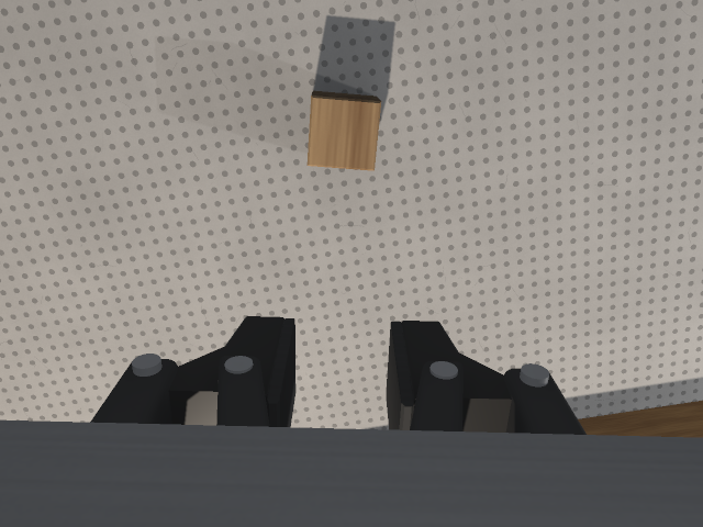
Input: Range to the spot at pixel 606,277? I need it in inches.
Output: Close to 13.8 inches.
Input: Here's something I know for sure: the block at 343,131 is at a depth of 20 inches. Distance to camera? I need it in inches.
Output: 20 inches from the camera.
